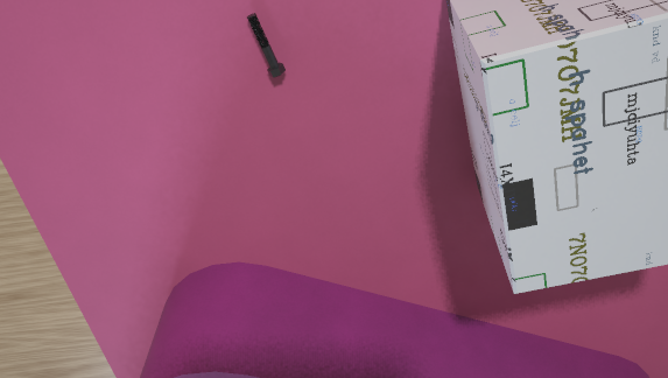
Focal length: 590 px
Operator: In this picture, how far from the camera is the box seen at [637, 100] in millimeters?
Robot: 129 mm
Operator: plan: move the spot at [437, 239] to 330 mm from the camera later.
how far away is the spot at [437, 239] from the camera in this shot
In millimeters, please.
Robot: 222 mm
